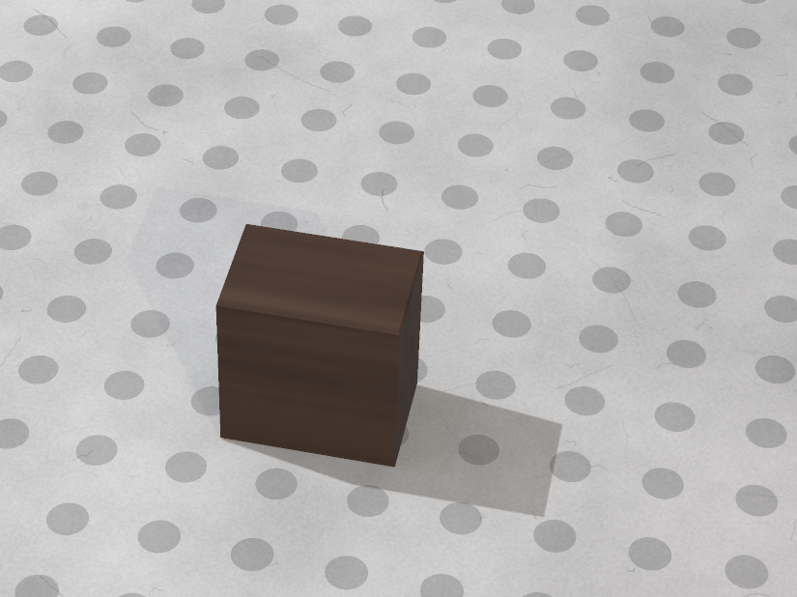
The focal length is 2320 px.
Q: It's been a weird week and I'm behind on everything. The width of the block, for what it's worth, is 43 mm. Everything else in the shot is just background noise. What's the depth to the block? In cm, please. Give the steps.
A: Actual size = 4.3 cm (your figure)
Edge pixels: (216, 329), (418, 360)
Size in pixels = √((418 − 216)² + (360 − 329)²) = 204 px
Distance from the camera = focal length × actual size / size in pixels = 2320 × 4.3 / 204 = 48.9 cm
